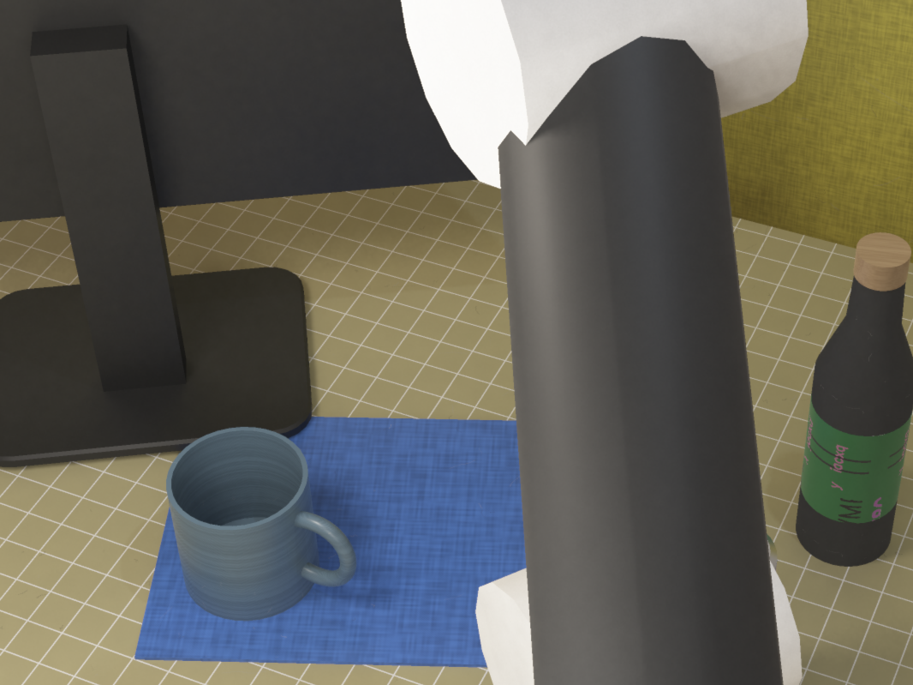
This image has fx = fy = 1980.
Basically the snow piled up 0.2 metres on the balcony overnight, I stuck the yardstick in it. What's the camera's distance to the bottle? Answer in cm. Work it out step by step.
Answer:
Physical span ~ 5.8 cm
Opposite edges: (812, 391), (912, 407)
Span in the image = sqrt((912 - 812)**2 + (407 - 391)**2) = 101 px
Depth = focal length * physical span / span in the image = 1980 * 5.8 / 101 = 113.7 cm
